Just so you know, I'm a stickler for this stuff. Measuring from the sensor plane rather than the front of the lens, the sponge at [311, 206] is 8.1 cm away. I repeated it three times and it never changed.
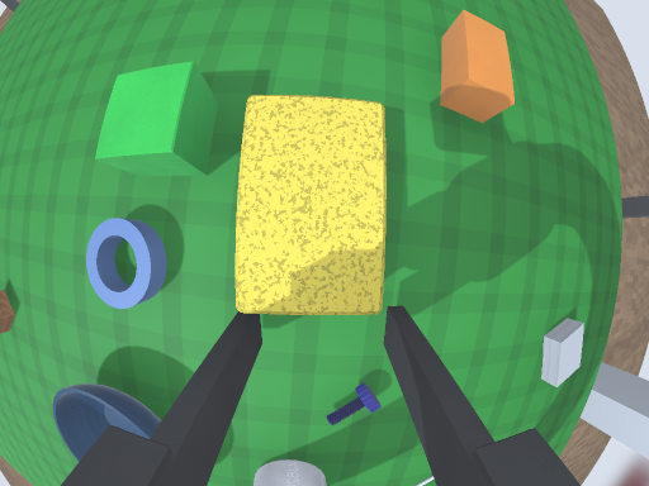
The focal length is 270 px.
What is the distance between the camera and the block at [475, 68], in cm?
Depth: 8.7 centimetres.
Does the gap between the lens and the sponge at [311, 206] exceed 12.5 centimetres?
no
